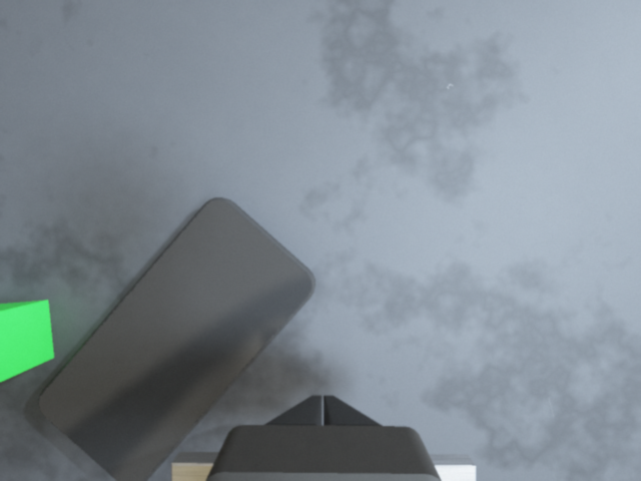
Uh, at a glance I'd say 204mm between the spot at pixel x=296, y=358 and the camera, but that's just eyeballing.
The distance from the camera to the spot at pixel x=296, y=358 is 172mm.
